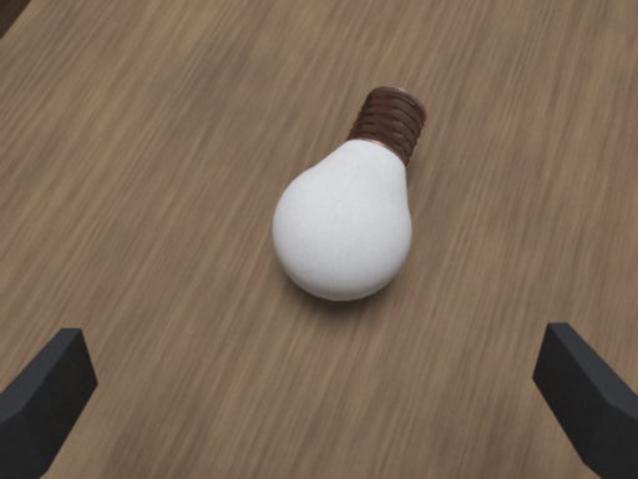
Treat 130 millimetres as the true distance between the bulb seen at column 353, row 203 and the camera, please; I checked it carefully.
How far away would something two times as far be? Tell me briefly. It works out to 260 millimetres.
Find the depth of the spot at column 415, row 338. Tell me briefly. The depth is 164 millimetres.
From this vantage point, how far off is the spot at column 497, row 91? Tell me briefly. Depth: 196 millimetres.
